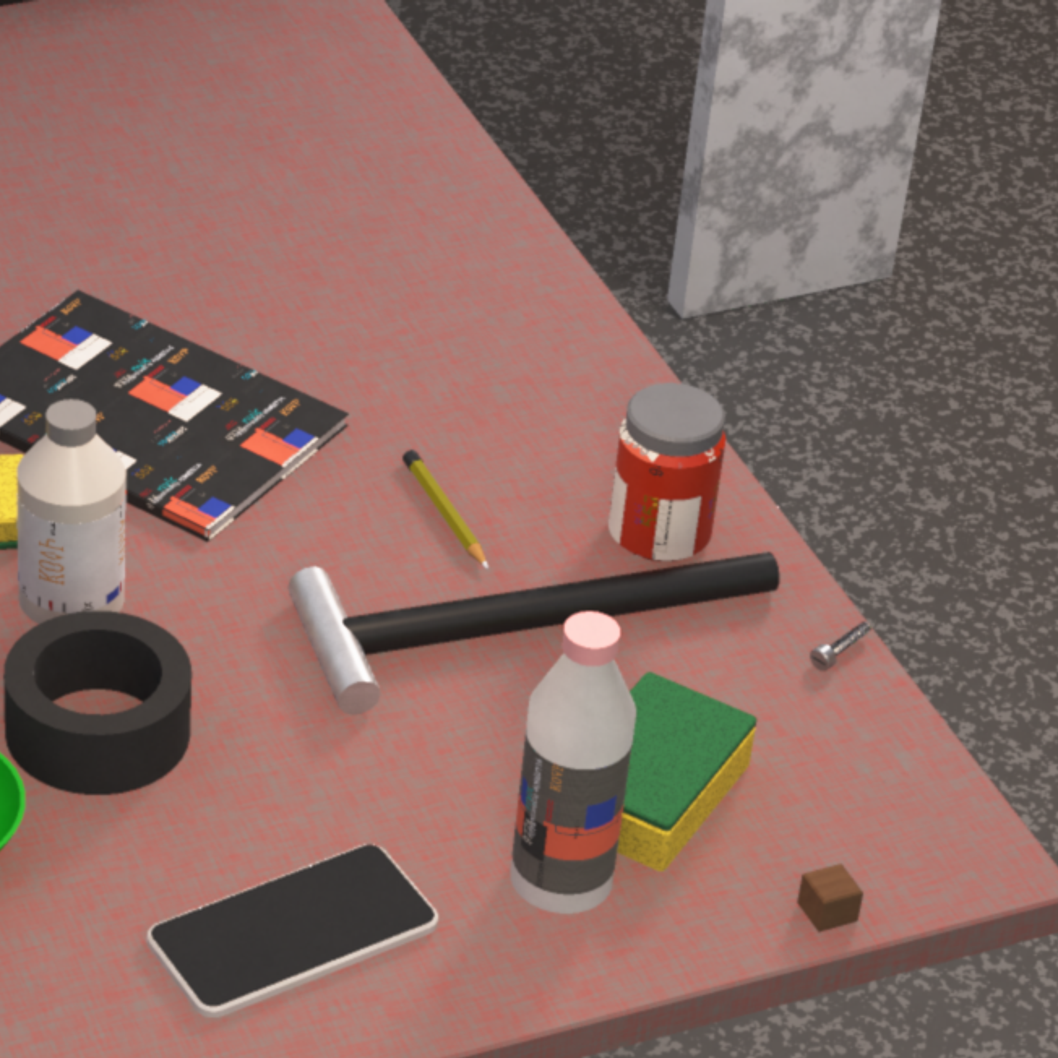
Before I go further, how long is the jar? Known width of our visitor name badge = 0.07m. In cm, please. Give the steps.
Distance ≈ 218.6 cm
Opposite edges: (655, 560), (680, 385)
Apparent size = √((680 - 655)² + (560 - 385)²) = 177 px
Focal length ≈ 3470 px
Physical size = distance × apparent size / focal length = 218.6 × 177 / 3470 = 11.2 cm
